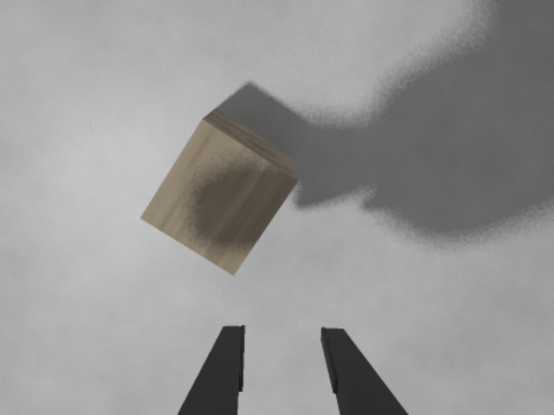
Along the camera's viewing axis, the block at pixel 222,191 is 19.8 centimeters out.
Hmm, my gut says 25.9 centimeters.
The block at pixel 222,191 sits 19.8 centimeters from the camera.
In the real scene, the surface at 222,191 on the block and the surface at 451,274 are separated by 12.6 centimeters, point to point.
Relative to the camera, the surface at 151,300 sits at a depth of 26.8 centimeters.
